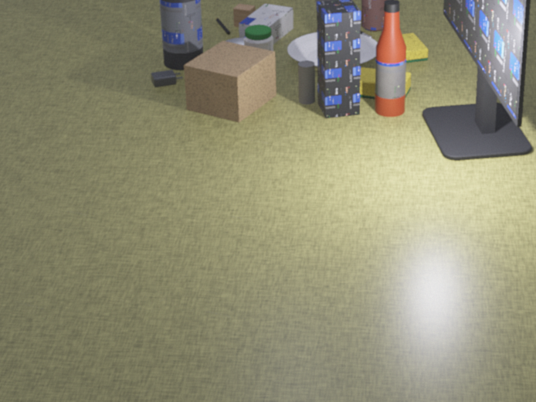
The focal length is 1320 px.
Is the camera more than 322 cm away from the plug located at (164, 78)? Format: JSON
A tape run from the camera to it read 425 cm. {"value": true}
